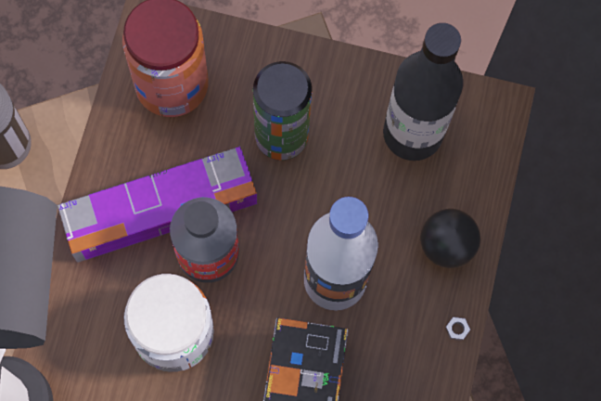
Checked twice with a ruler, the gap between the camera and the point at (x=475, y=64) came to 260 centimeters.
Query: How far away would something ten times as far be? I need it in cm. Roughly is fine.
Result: Going by the figure you gave, it's 2600 centimeters.
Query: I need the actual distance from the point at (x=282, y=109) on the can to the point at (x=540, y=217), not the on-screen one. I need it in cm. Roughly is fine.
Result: 75 centimeters
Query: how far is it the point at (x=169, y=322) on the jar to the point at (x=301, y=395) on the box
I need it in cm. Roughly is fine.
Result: Straight line: 15 centimeters.
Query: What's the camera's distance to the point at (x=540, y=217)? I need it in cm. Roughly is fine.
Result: The depth is 193 centimeters.
